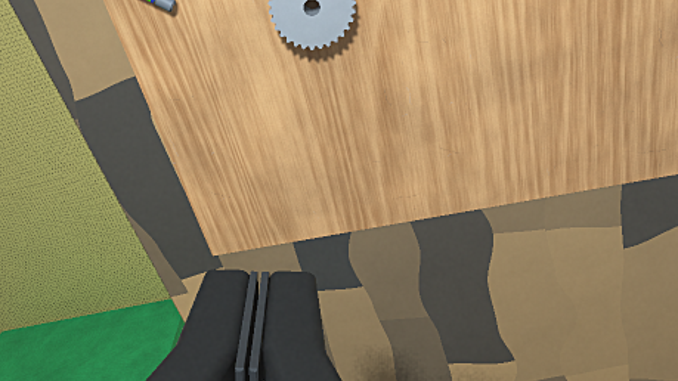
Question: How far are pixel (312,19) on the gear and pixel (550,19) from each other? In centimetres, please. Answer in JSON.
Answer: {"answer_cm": 14.2}

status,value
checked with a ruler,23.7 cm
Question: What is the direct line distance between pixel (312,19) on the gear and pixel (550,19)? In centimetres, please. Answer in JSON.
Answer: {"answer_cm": 23.7}

